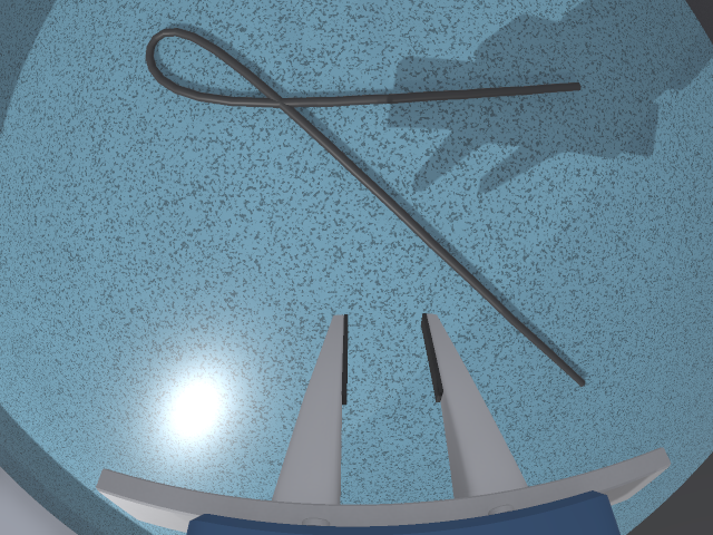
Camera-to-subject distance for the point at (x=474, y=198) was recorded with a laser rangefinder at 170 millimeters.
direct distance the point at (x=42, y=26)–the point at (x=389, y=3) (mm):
228
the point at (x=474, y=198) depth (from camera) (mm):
170
